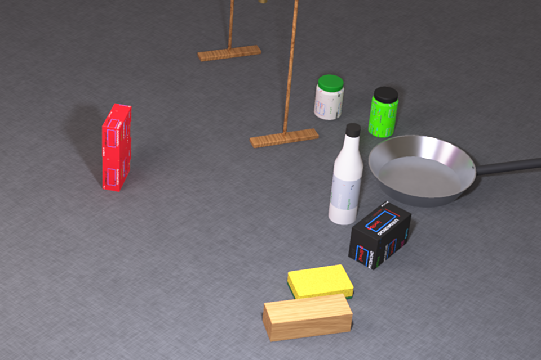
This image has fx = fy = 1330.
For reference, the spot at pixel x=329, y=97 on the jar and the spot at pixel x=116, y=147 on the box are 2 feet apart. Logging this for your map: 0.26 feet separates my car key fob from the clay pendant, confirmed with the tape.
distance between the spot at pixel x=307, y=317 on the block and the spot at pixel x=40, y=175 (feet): 3
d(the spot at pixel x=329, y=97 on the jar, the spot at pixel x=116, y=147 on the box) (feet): 2
